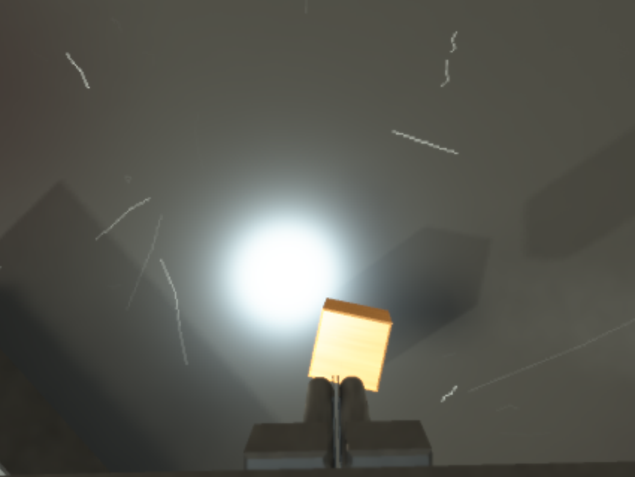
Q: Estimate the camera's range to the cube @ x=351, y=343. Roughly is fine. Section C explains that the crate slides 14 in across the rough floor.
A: Approx. 7 in
